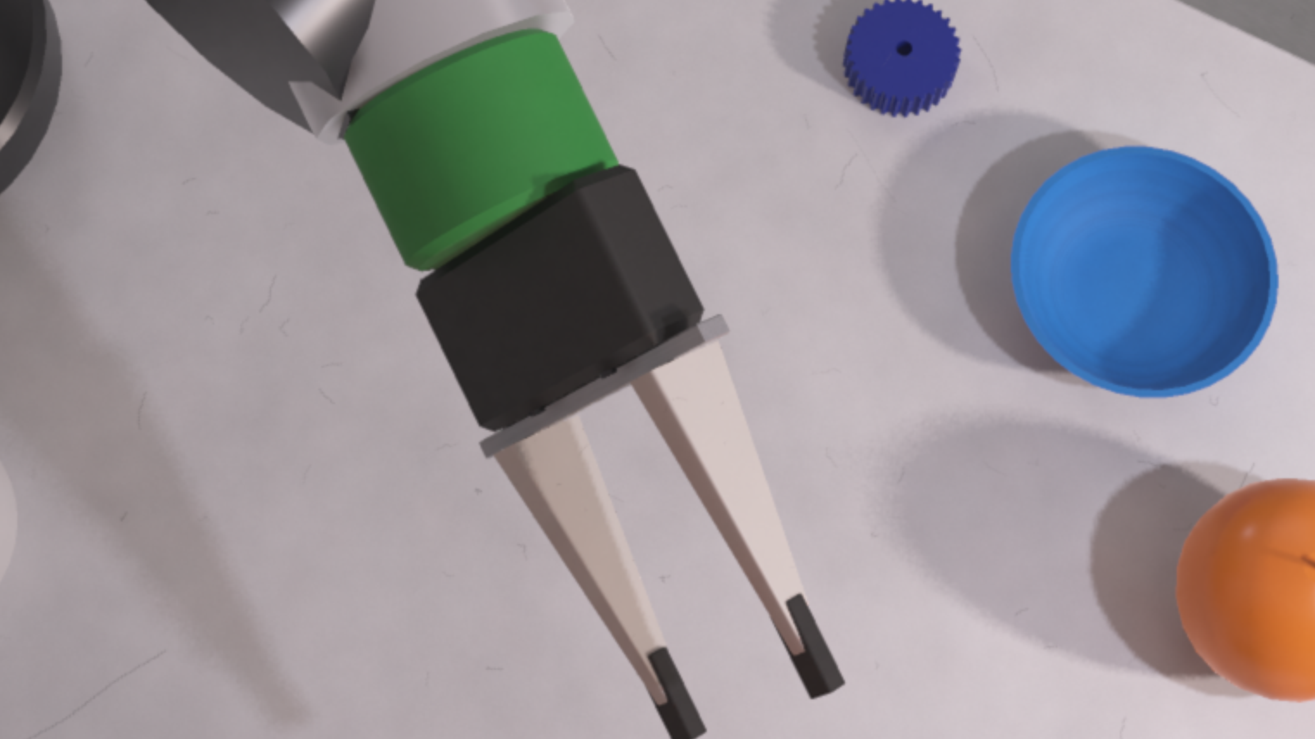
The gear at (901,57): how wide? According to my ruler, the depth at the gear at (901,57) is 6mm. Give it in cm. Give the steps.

6mm can't be right, so I'll go by the picture.
Depth ≈ 88.2 cm
Endpoints: (845, 56), (958, 56)
Size in pixels = 958 - 845 = 113 px
Focal length ≈ 2370 px
Actual size = depth · size in pixels / focal length = 88.2 · 113 / 2370 = 4.2 cm
